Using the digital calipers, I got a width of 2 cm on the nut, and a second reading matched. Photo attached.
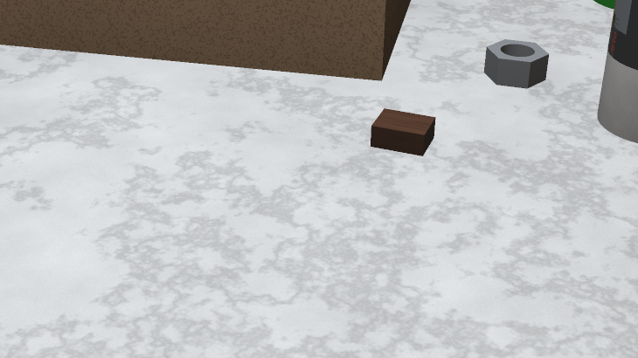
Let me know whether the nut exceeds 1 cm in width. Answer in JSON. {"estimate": true}
